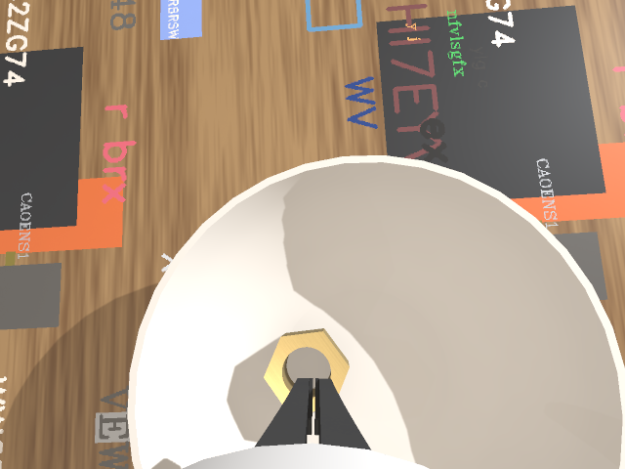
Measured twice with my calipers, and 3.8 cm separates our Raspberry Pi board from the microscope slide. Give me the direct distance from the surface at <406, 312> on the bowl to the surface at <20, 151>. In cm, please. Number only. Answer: 22
